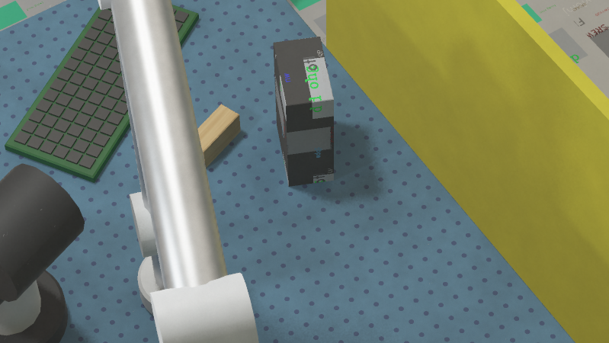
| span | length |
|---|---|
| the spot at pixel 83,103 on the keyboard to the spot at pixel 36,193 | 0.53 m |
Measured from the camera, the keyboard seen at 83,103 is 2.87 m away.
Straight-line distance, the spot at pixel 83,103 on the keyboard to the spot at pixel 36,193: 0.53 m.
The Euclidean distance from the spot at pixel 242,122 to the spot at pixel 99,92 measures 0.24 m.
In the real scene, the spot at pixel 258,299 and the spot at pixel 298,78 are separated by 0.33 m, point to point.
